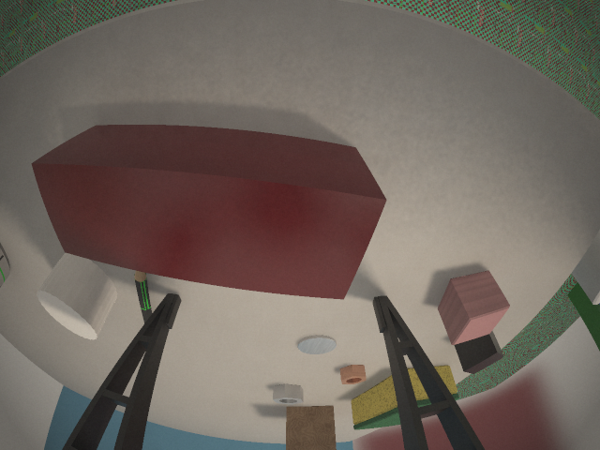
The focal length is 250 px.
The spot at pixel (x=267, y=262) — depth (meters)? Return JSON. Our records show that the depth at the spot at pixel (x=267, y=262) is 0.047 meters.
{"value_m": 0.047}
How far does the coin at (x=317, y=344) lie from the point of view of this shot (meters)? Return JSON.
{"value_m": 0.114}
